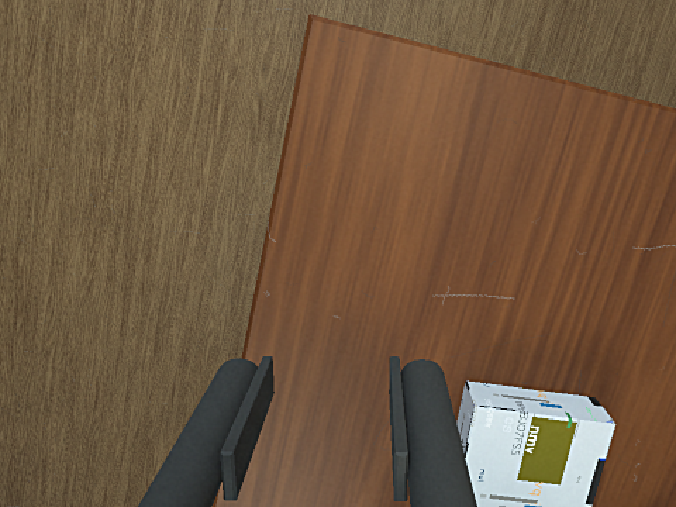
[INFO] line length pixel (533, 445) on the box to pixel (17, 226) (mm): 1144
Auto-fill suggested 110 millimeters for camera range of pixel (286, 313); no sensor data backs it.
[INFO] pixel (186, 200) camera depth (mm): 1110
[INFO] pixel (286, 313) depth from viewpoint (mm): 254
